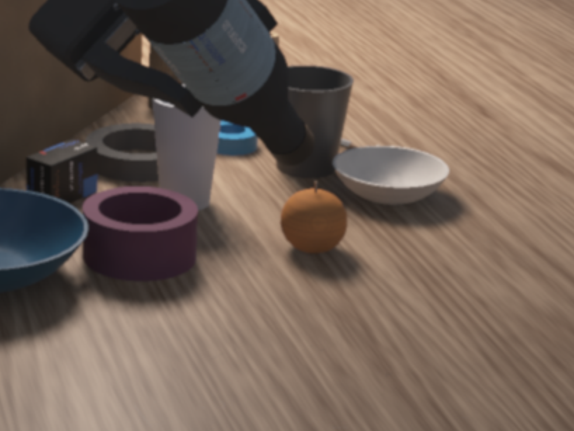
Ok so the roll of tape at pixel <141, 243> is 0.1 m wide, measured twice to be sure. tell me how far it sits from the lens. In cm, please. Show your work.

Real size = 10.0 cm (given)
Edges: (87, 233), (197, 233)
Size in pixels = 197 − 87 = 110 px
Focal length ≈ 1650 px
Depth = focal length × real size / size in pixels = 1650 × 10.0 / 110 = 150.0 cm
